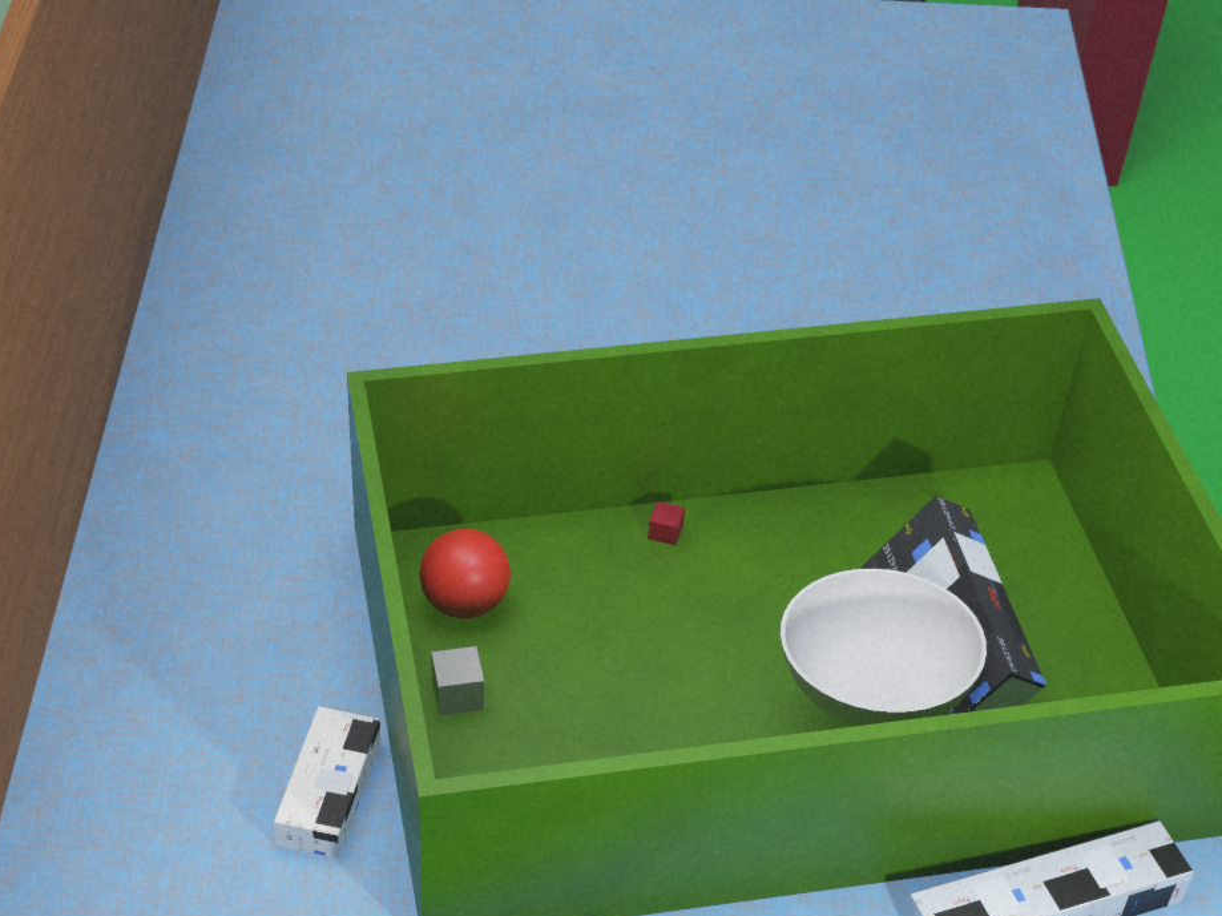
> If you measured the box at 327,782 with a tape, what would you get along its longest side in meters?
0.11m.
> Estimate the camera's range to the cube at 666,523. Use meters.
1.72m.
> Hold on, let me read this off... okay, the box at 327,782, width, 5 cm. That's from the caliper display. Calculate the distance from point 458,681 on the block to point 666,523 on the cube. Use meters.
0.23m.
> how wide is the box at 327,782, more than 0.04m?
Yep.
